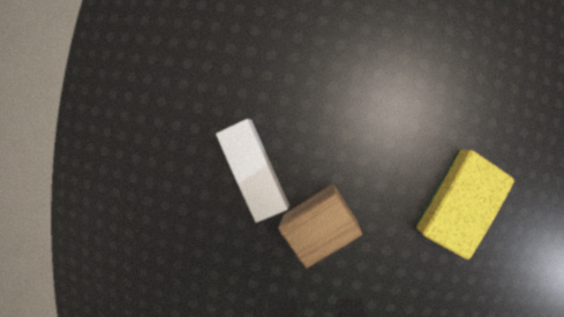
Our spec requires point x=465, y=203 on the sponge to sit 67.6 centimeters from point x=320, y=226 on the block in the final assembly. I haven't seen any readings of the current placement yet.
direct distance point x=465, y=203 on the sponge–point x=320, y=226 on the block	13.5 centimeters
